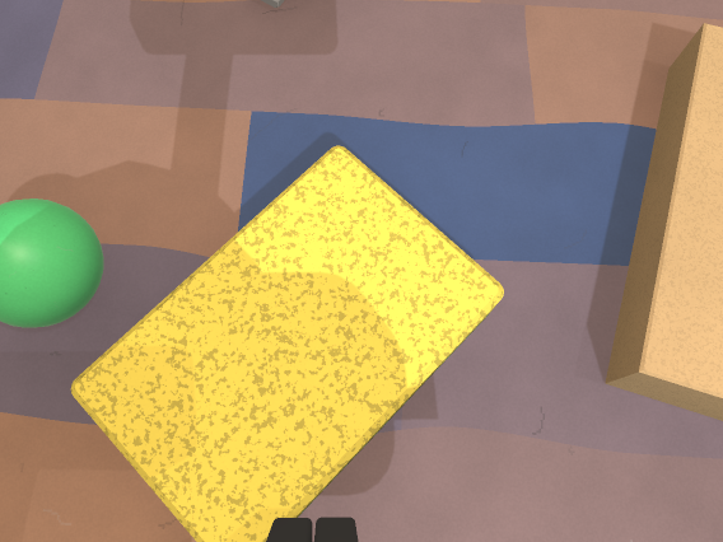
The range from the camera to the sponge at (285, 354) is 0.177 m.
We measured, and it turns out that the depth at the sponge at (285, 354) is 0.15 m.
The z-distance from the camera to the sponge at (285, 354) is 0.15 m.
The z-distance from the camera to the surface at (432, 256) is 0.157 m.
